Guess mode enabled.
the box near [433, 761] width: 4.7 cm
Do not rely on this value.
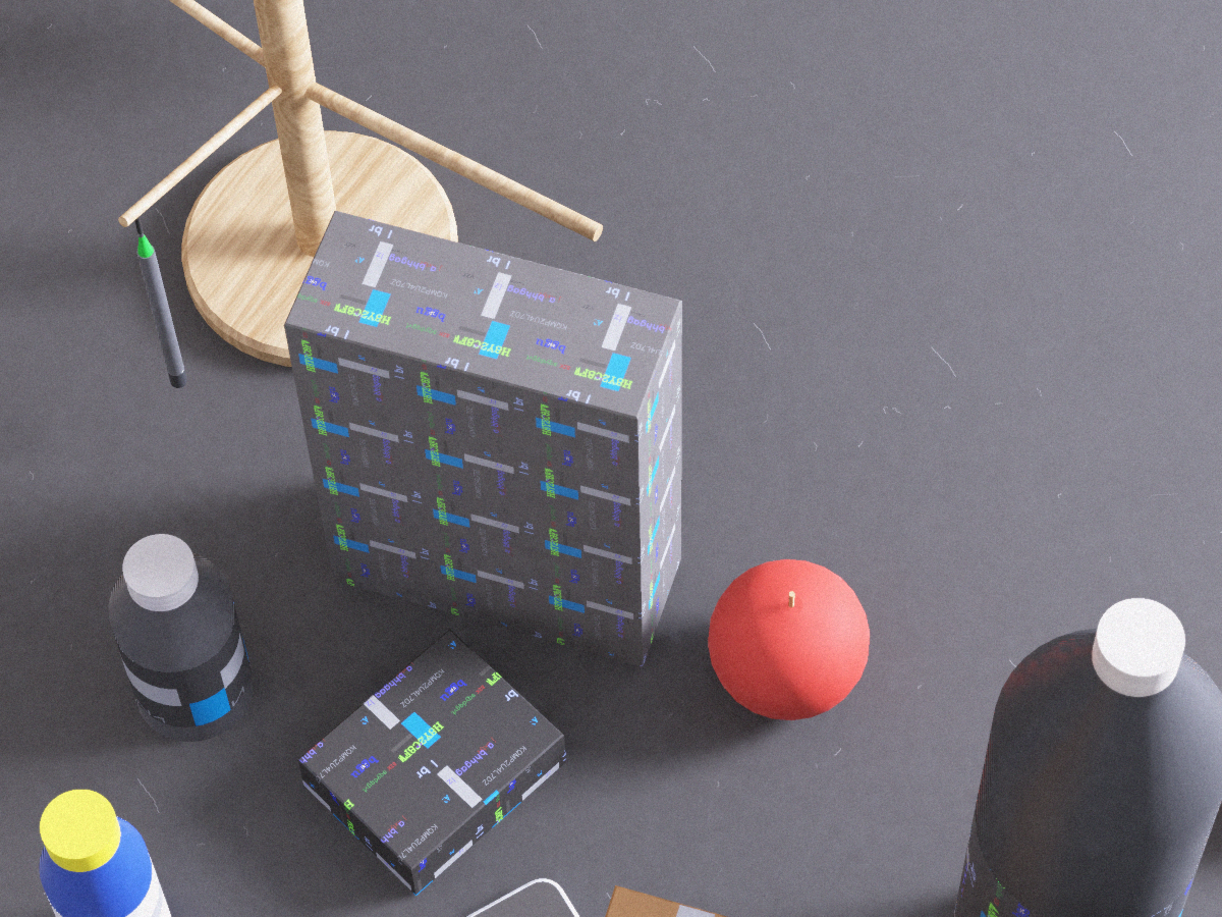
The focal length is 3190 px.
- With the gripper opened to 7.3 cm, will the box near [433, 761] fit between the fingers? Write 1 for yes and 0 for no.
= 0
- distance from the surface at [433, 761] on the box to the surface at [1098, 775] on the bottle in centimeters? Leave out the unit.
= 36
